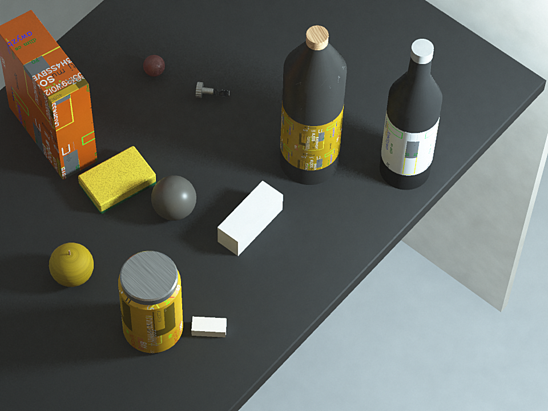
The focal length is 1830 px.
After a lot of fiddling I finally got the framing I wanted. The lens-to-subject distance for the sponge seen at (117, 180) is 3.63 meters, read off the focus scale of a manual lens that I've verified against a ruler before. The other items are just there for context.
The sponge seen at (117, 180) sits 3.63 meters from the camera.
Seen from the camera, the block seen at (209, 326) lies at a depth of 3.48 meters.
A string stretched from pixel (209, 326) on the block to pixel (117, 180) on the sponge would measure 0.37 meters.
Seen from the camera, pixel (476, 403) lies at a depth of 4.61 meters.
